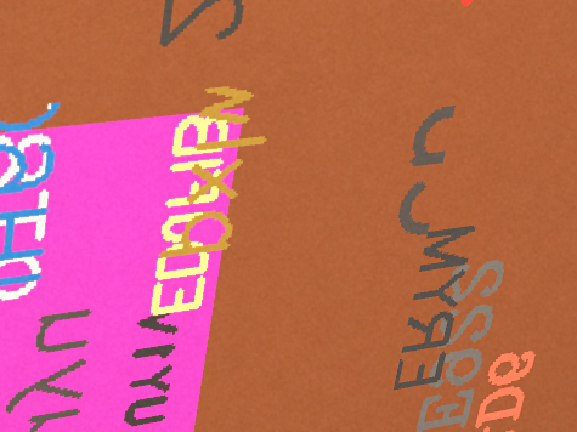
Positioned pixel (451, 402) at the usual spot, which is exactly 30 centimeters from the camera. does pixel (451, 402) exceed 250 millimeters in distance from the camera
yes
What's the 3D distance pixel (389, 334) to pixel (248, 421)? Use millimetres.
24
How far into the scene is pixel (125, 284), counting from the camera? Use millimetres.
257
